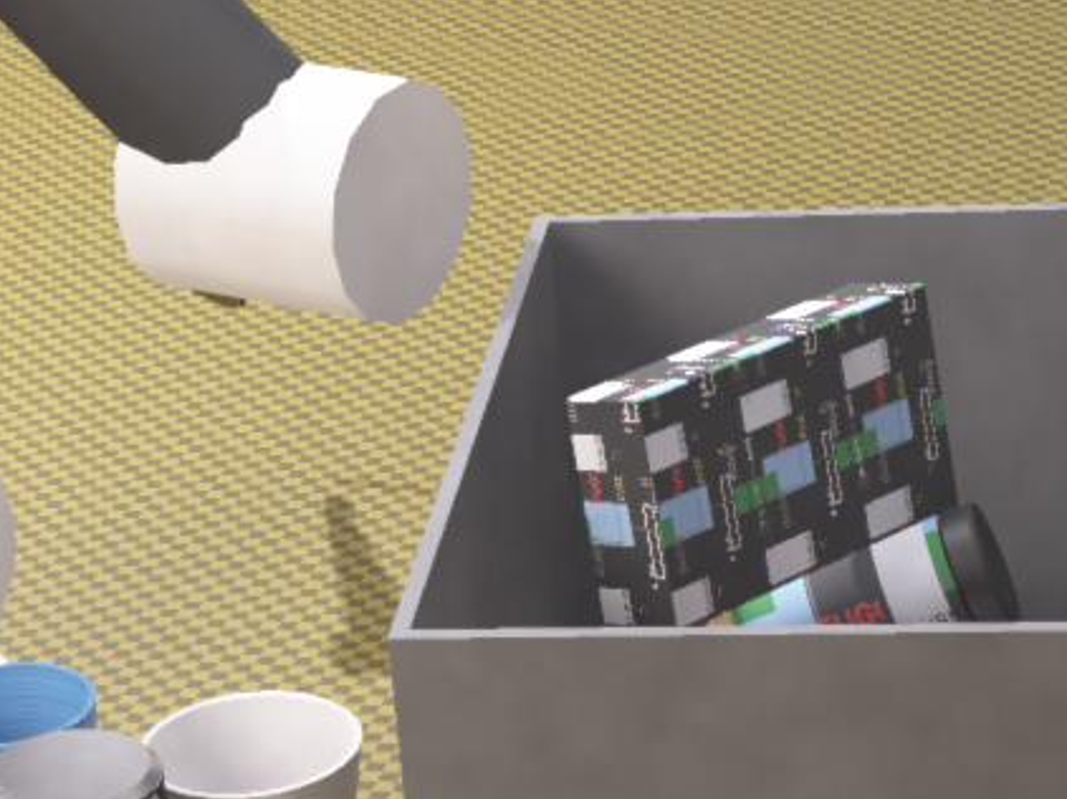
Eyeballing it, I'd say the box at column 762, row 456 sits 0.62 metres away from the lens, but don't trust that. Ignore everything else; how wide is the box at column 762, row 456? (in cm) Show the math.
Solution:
Distance ≈ 182.6 cm
Endpoints: (718, 339), (811, 571)
Span in the image = √((811 - 718)² + (571 - 339)²) = 250 px
Focal length ≈ 4720 px
Actual span = distance × span in the image / focal length = 182.6 × 250 / 4720 = 9.7 cm
